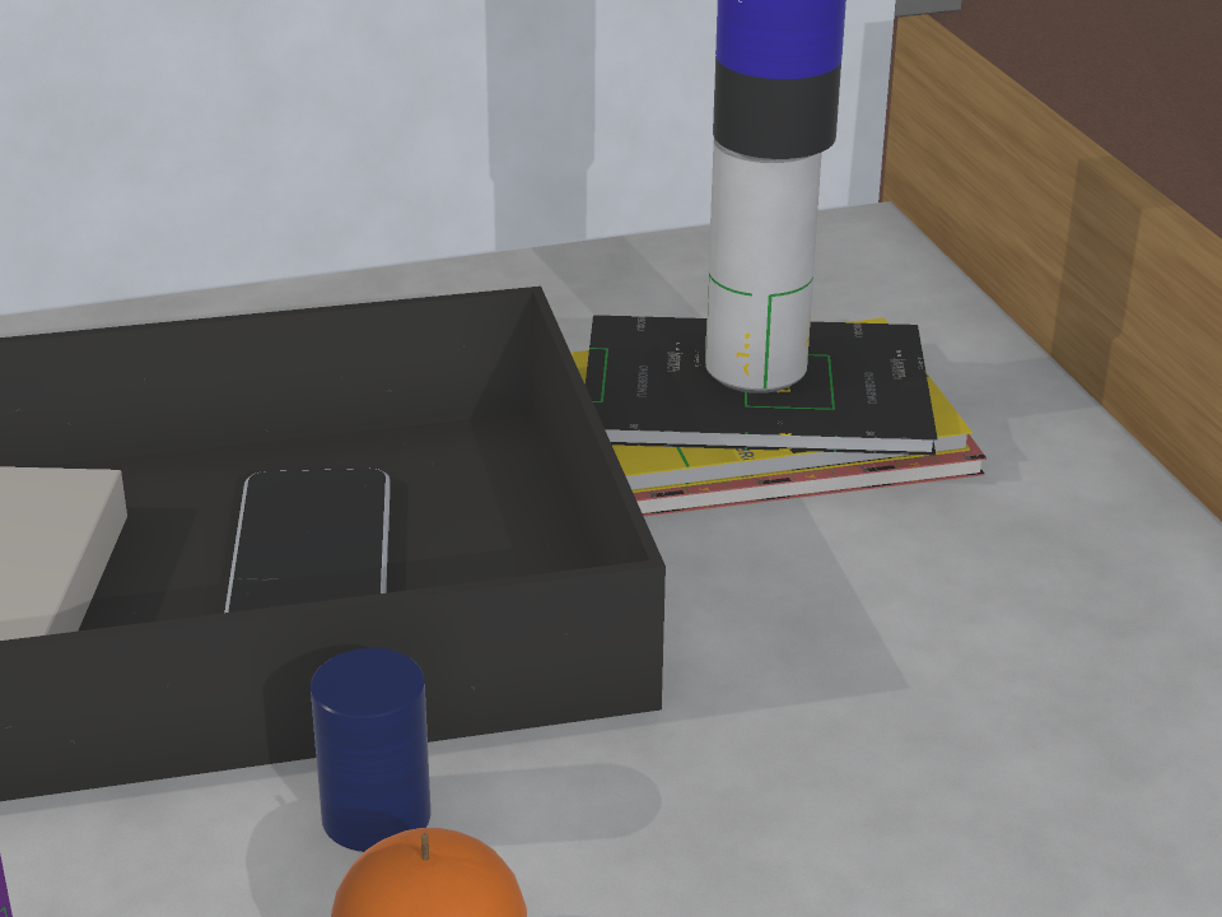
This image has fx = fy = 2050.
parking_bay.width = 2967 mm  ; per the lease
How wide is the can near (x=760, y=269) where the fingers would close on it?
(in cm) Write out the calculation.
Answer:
Distance ~ 102.5 cm
Endpoints: (709, 264), (813, 271)
Apparent span = sqrt((813 - 709)**2 + (271 - 264)**2) = 104 px
Actual span = distance * apparent span / focal length = 102.5 * 104 / 2050 = 5.2 cm
